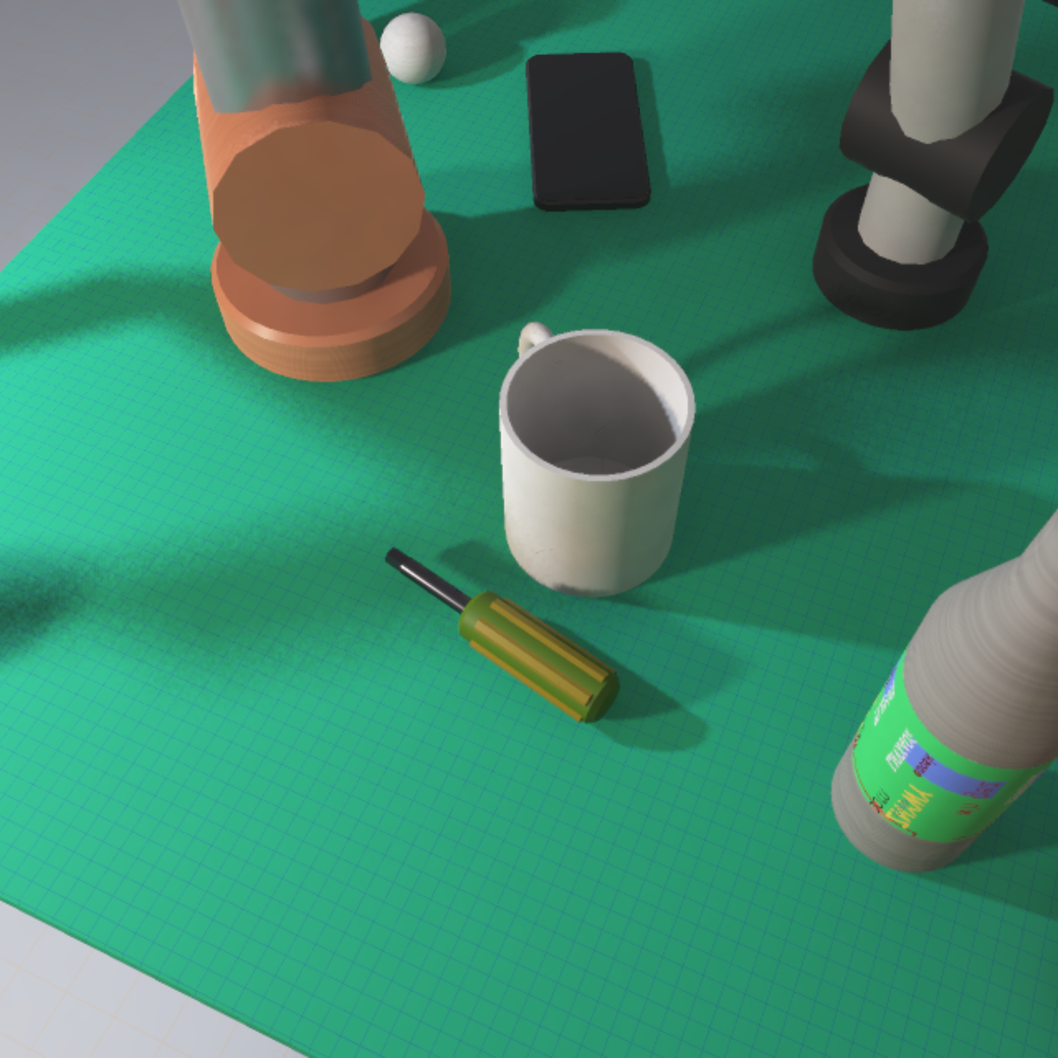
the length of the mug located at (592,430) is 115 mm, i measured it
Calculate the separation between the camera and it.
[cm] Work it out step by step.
Actual size ≈ 11.5 cm (given)
Opposite edges: (563, 592), (610, 331)
Apparent size = √((610 − 563)² + (592 − 331)²) = 265 px
Focal length ≈ 1130 px
Distance = focal length × actual size ÷ apparent size = 1130 × 11.5 ÷ 265 = 49.0 cm
